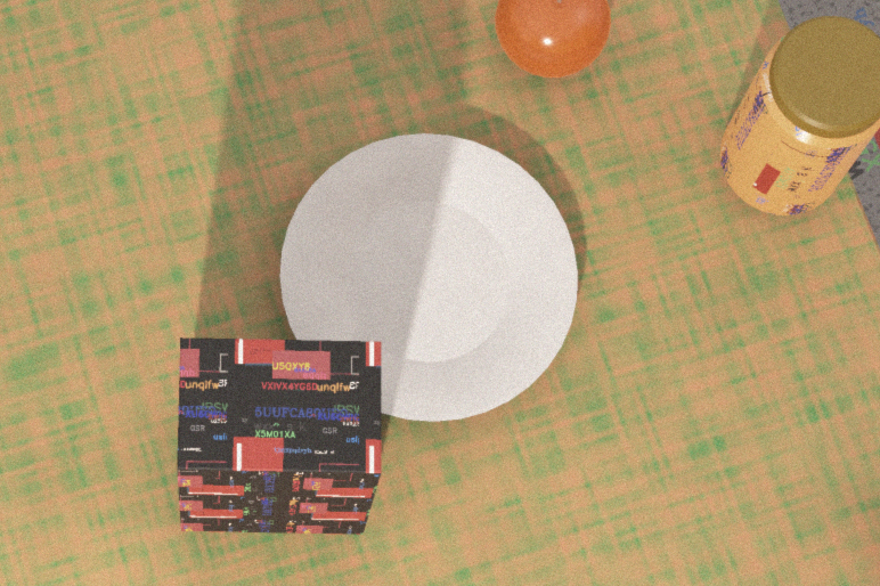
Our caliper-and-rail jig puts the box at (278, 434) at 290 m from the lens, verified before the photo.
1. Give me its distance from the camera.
I think there's been a mix-up: it looks like 1.21 m, not 290 m.
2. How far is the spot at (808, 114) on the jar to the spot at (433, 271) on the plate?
0.22 m
